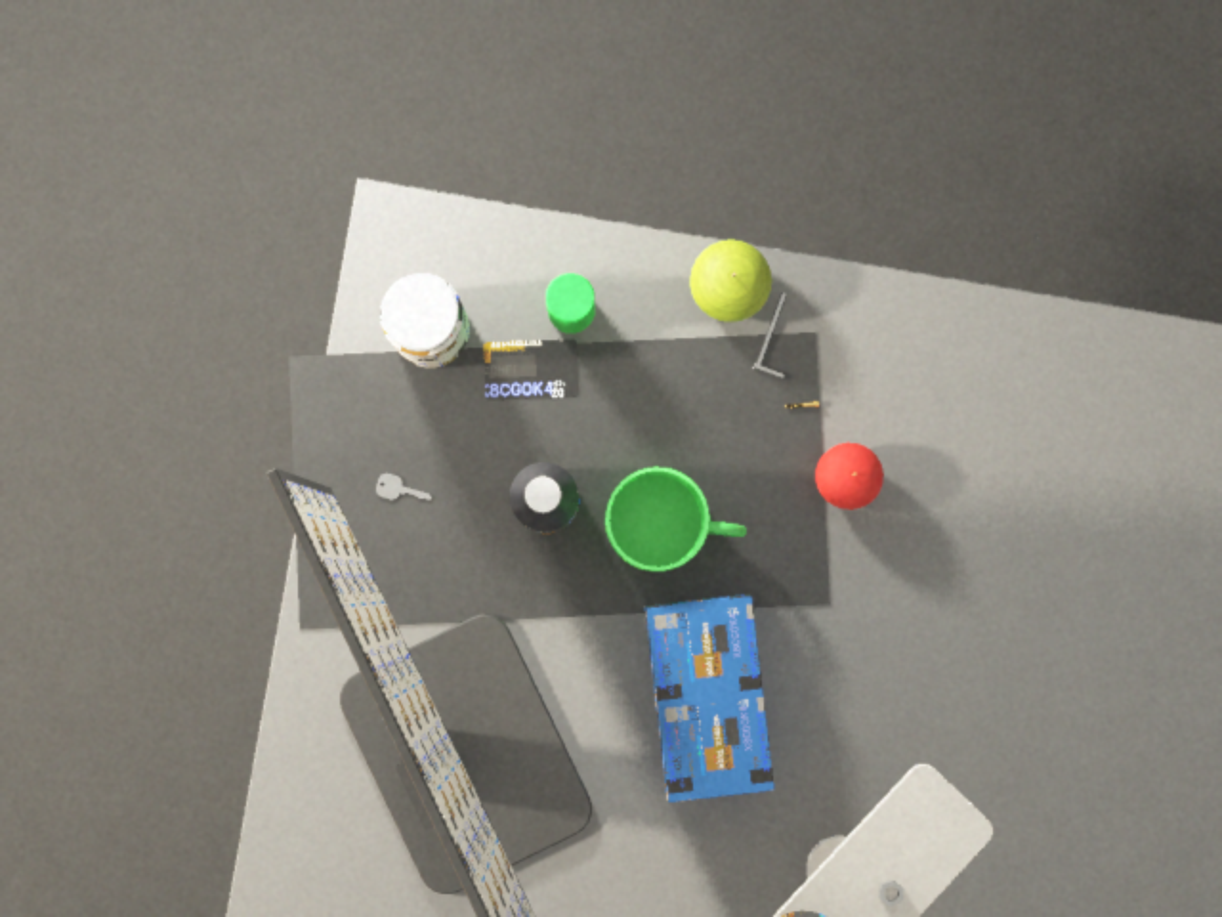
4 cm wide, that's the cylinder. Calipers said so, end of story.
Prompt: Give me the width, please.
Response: 4 cm

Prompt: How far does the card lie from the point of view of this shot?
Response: 184 cm

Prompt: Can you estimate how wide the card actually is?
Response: 5 cm

